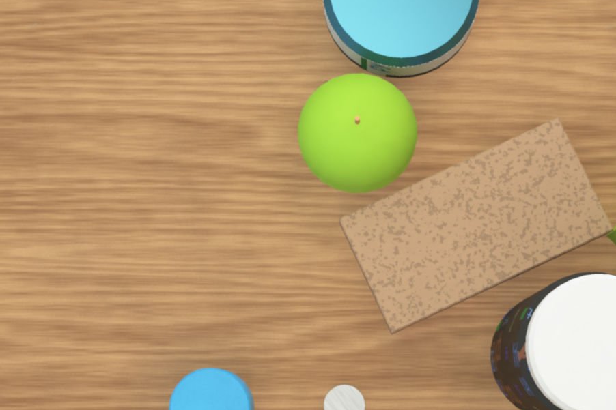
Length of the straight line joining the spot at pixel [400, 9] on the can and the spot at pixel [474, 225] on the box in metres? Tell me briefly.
It's about 0.123 metres.
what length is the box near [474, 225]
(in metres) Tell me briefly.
It comes to about 0.132 metres.
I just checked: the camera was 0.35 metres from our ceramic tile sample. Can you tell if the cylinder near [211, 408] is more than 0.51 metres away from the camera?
yes
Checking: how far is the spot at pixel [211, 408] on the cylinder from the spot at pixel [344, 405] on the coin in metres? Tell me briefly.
Around 0.074 metres, point to point.
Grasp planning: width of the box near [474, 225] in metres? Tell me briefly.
0.067 metres, roughly.
